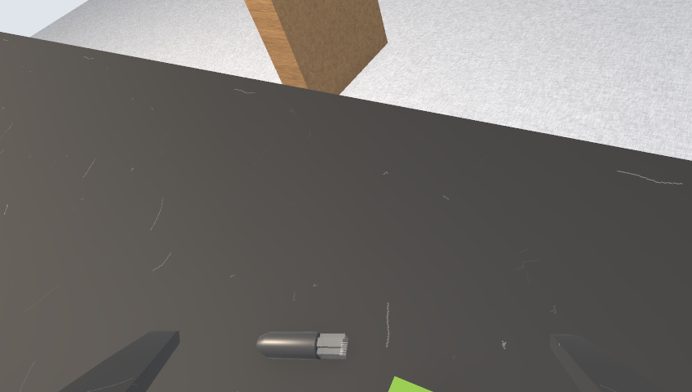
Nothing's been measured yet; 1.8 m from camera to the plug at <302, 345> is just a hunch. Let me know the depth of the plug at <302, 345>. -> 0.242 m
